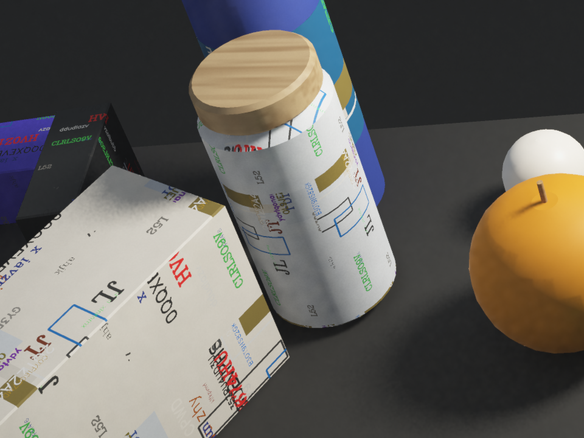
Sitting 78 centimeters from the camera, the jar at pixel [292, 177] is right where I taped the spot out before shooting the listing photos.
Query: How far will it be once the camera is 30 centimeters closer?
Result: 48 centimeters
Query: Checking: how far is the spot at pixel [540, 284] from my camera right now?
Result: 74.1 centimeters
